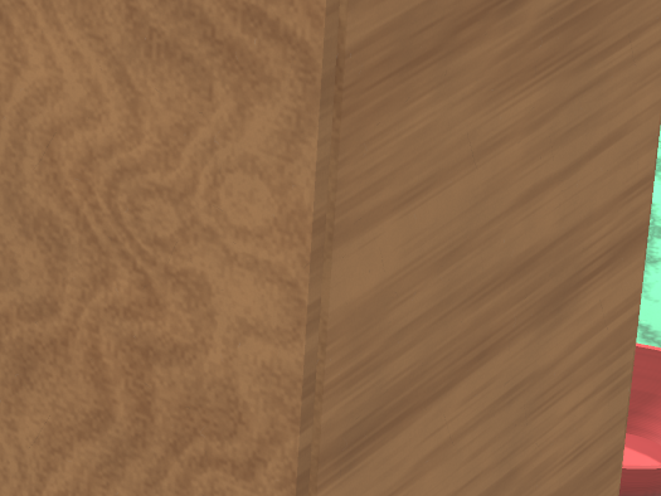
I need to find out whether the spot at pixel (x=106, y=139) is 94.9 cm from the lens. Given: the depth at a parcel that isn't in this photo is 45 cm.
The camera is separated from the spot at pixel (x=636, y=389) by 167 cm.
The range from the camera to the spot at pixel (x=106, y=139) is 124.7 cm.
